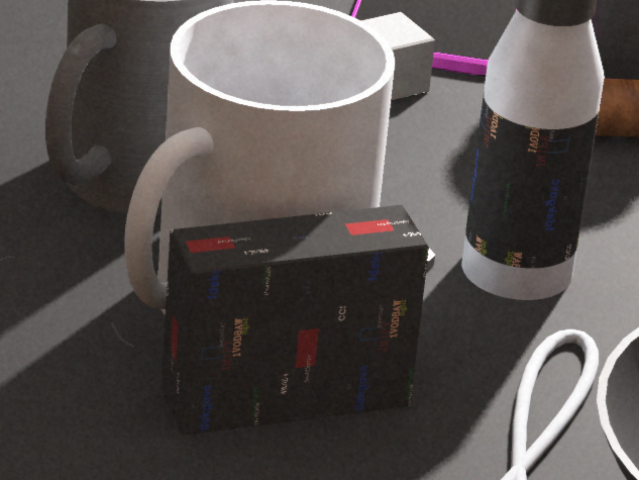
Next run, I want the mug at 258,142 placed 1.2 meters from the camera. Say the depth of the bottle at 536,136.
1.017 meters
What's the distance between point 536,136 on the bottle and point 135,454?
0.197 meters
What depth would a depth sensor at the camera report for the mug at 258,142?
0.959 meters
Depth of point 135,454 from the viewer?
0.954 meters
